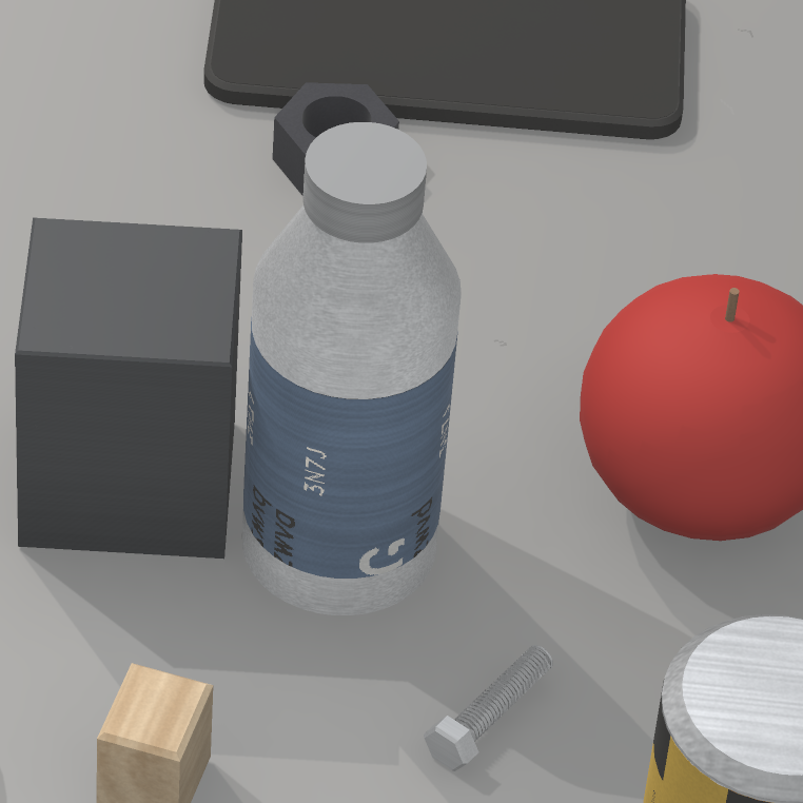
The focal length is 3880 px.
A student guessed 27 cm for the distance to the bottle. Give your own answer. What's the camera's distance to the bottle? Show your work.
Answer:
Real span: about 5.2 cm
Edges: (249, 363), (453, 374)
Span in pixels = sqrt((453 - 249)^2 + (374 - 363)^2) = 204 px
Depth = focal length * real span / span in pixels = 3880 * 5.2 / 204 = 98.9 cm
